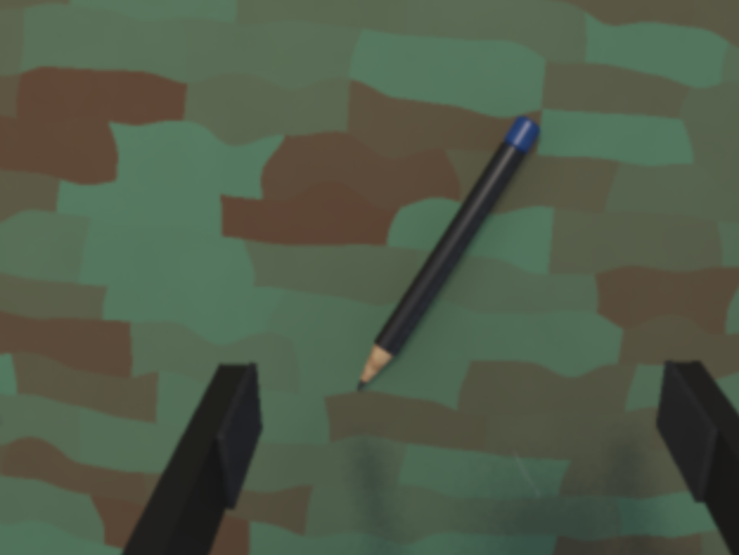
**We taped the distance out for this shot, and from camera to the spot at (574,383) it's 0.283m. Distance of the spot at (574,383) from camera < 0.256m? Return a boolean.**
false

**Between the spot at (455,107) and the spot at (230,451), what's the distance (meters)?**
0.168m

